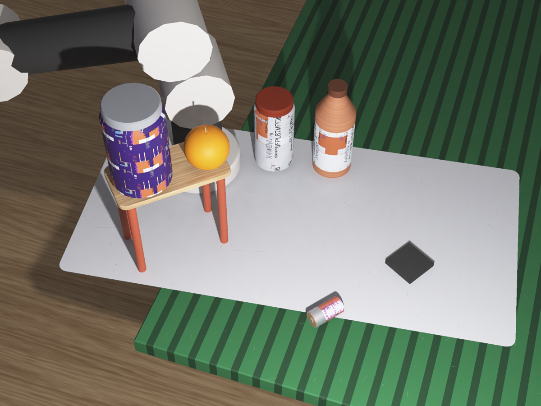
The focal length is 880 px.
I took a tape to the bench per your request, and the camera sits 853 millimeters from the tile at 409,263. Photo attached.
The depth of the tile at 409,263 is 853 millimeters.
